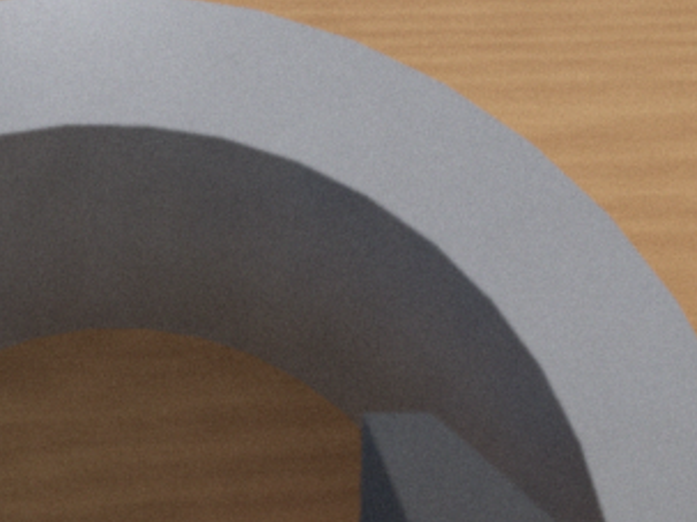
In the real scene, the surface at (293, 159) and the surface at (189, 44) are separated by 0.6in, point to point.
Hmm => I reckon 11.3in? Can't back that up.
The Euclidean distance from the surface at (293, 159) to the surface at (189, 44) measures 0.6in.
